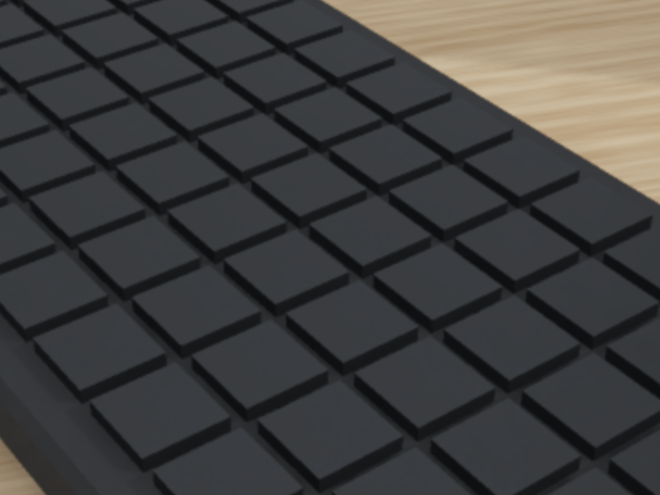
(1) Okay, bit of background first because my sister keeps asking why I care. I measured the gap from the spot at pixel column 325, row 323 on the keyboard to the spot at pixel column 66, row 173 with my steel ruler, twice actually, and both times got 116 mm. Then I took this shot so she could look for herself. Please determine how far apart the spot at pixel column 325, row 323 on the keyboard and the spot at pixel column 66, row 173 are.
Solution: Straight line: 116 mm.
